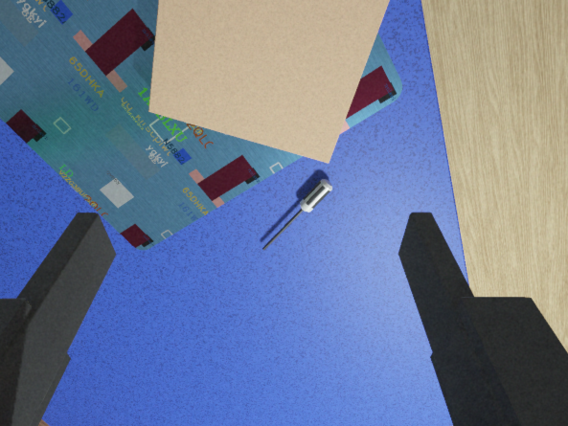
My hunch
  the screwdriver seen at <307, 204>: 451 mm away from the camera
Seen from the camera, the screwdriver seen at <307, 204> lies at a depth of 416 mm.
